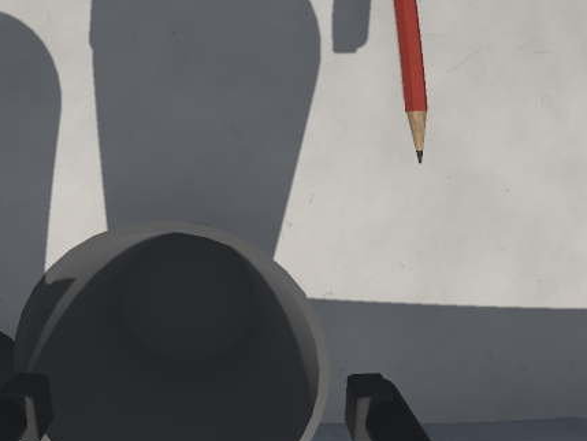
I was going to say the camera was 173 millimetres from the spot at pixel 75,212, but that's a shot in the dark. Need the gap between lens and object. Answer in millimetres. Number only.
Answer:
230
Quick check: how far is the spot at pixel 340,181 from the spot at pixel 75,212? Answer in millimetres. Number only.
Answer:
112
